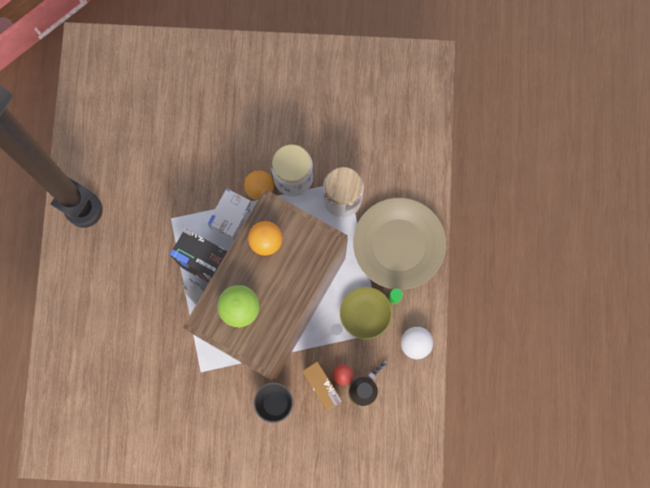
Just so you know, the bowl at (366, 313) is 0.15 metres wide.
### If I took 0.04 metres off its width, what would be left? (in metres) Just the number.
0.11

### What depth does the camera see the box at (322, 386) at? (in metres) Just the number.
2.57

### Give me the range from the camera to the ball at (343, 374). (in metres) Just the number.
2.74

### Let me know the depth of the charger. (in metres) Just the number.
2.81

